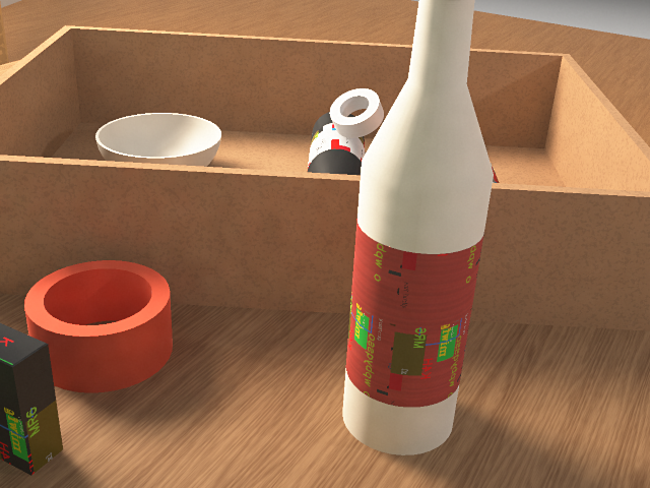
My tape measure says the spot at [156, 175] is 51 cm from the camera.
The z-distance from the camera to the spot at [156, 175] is 51 cm.
